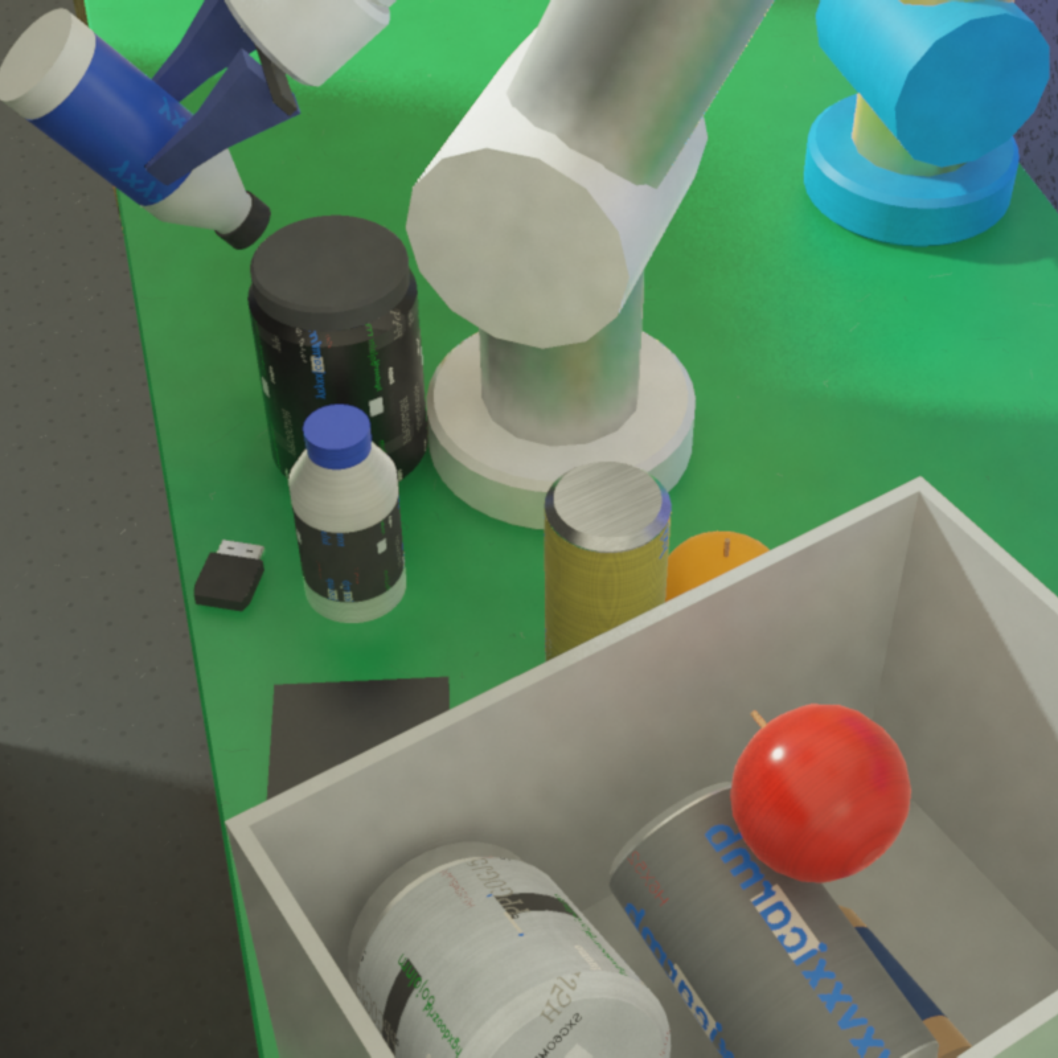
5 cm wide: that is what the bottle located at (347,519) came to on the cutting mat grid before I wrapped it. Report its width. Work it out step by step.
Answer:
Physical size ≈ 5.0 cm, as given
So the width is 5.0 cm.
